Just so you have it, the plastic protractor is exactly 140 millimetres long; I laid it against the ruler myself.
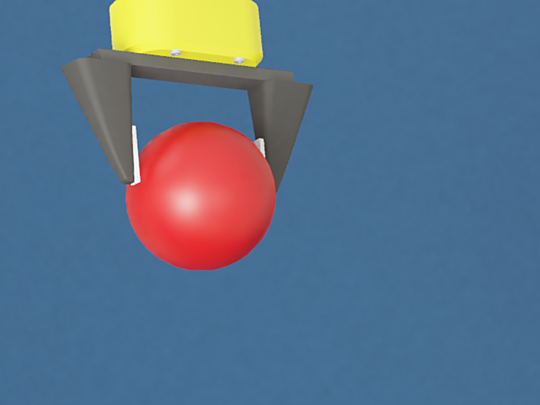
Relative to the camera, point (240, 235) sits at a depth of 1091 millimetres.
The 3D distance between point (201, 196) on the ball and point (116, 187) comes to 1785 millimetres.
